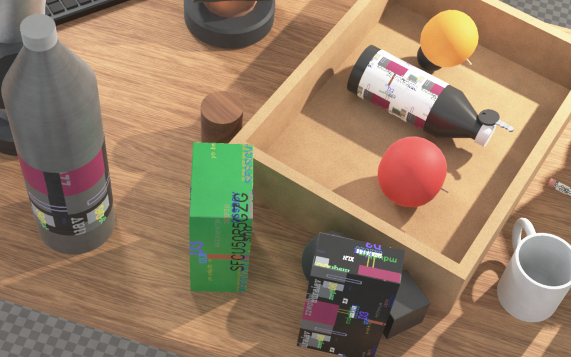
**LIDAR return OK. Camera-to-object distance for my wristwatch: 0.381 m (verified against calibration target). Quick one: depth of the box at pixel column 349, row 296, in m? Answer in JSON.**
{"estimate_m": 0.889}

